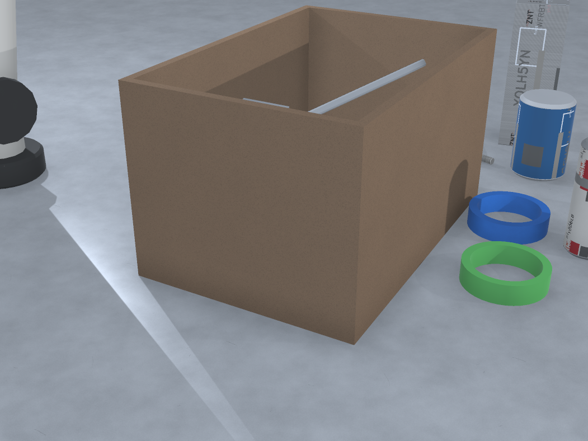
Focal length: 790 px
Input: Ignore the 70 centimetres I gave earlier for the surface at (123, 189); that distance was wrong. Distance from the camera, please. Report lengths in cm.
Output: 106.1
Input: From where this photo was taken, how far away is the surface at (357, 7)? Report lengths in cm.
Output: 204.4
